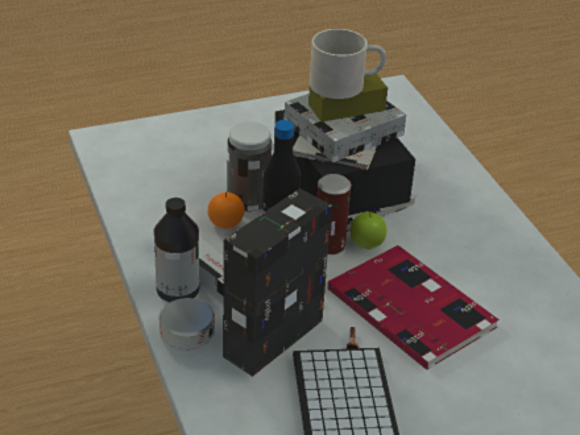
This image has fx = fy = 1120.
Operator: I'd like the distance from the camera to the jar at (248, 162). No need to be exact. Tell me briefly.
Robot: Maybe 6 ft.
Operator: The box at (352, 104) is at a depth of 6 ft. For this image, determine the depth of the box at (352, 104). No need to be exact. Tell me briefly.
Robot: According to the information above, 6 ft.
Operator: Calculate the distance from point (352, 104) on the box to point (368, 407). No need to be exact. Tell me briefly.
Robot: I get 2 ft.
